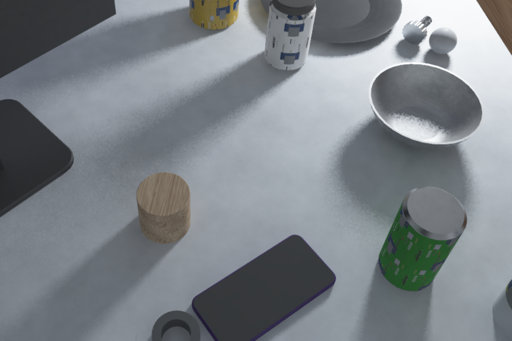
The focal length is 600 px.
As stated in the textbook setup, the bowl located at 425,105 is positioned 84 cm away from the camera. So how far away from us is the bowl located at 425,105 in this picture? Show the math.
Depth = 84.0 cm (your figure)
No estimate is needed, so the answer is 84.0 cm.
